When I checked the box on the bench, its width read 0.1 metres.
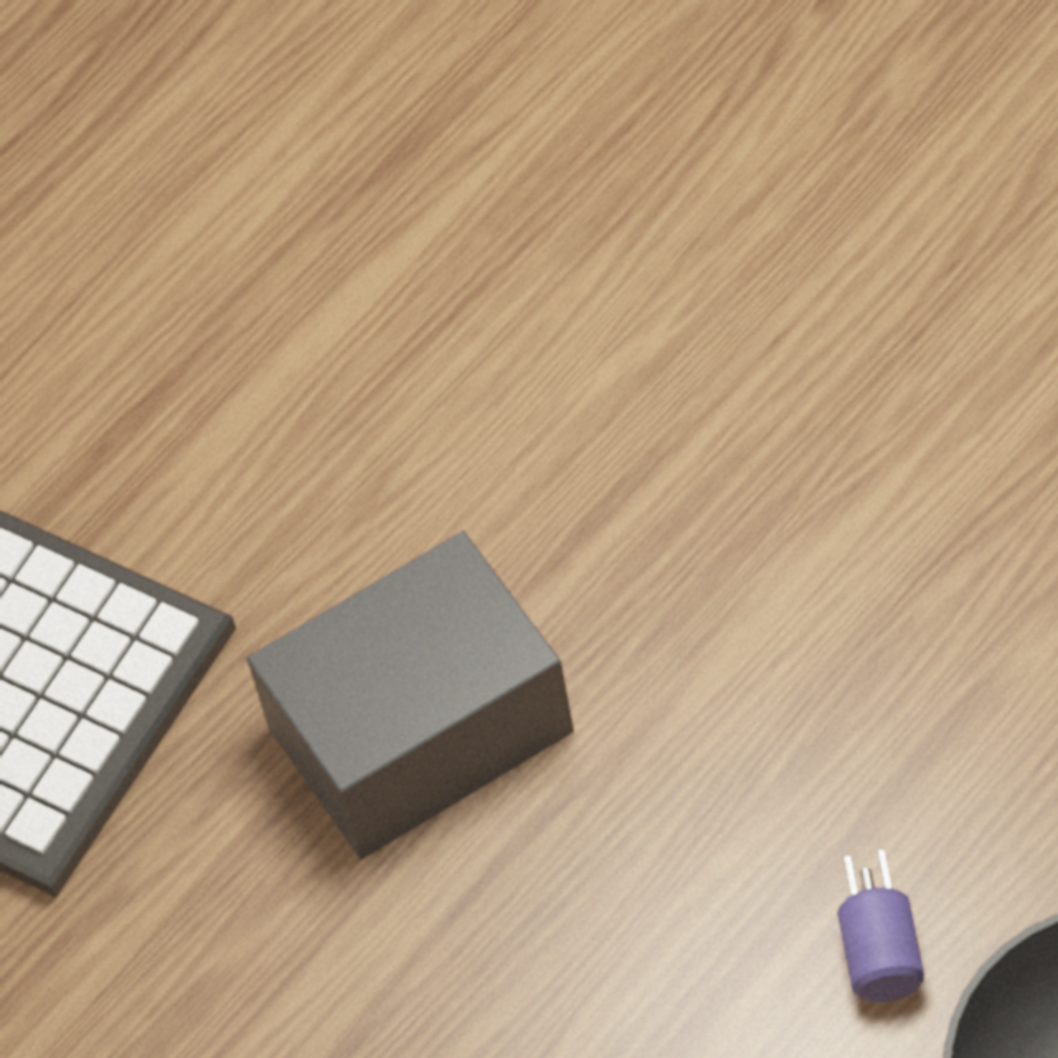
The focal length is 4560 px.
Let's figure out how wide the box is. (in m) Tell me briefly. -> Based on your figure, 0.1 metres.
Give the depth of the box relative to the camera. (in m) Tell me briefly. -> Depth: 1.61 metres.
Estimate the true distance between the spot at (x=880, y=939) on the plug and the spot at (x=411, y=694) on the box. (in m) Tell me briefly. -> 0.19 metres
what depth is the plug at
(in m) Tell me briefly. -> The camera is 1.59 metres from the plug.
